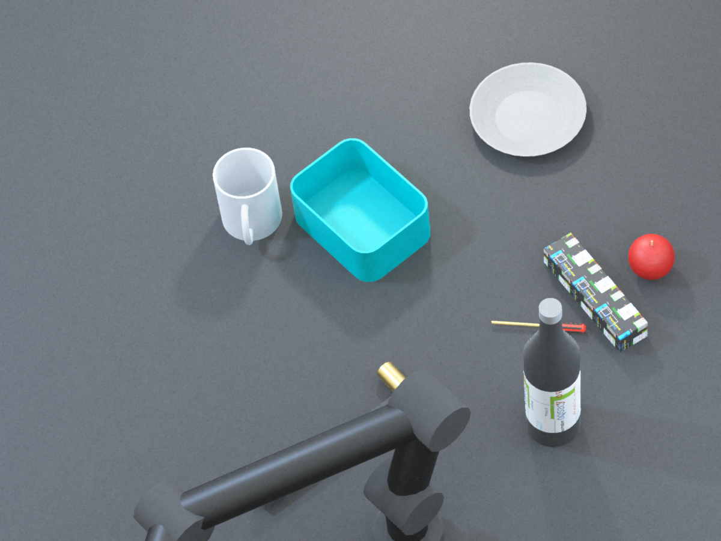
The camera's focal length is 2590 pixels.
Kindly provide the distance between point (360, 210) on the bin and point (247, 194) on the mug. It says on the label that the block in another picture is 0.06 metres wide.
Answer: around 0.17 metres
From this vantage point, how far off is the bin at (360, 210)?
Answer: around 3.83 metres
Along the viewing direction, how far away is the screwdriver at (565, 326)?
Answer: around 3.68 metres
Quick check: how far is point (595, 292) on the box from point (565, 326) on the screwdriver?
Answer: around 0.06 metres
